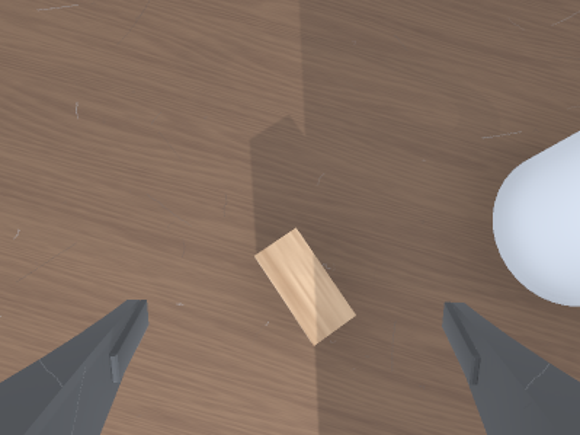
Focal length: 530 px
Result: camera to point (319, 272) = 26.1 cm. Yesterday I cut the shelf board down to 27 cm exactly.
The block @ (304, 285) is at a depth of 26 cm.
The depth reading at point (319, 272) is 26.1 cm.
